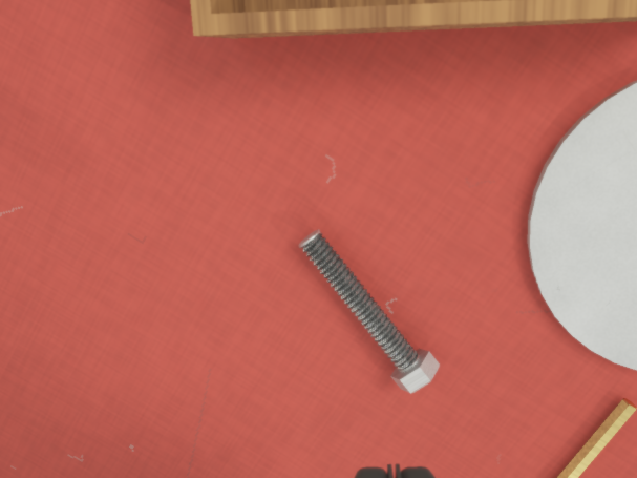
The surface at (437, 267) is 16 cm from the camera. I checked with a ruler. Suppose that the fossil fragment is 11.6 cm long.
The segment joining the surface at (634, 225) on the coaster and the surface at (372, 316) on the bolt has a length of 6.4 cm.
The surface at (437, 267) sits 16 cm from the camera.
